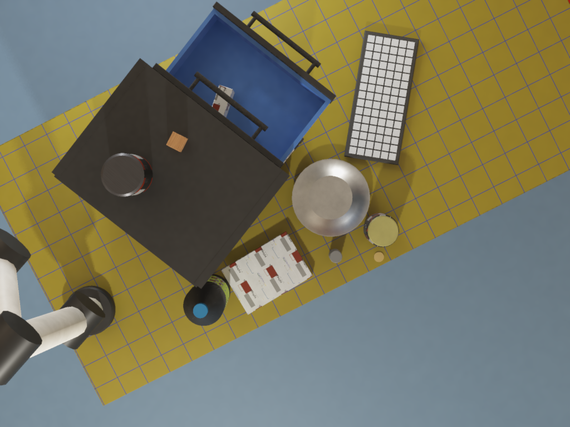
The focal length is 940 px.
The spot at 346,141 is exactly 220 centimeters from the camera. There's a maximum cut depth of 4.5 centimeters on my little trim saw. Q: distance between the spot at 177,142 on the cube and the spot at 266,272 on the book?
Straight line: 62 centimeters.
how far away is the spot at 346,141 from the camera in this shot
220 centimeters.
